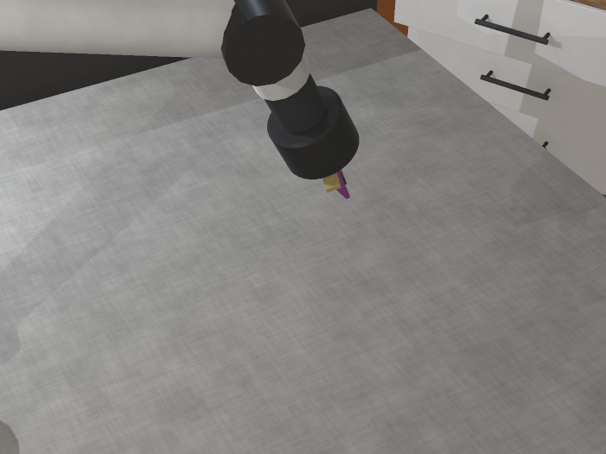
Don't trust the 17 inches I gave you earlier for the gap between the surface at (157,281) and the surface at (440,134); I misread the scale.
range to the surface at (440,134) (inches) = 64.1
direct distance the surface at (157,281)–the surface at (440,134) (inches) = 19.7
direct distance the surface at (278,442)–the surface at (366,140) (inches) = 22.3
